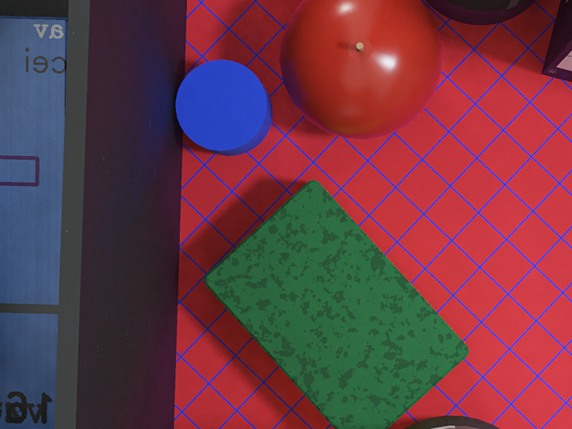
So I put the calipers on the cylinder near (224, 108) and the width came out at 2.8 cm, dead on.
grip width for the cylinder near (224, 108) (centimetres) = 2.8
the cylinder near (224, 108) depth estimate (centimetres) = 45.9
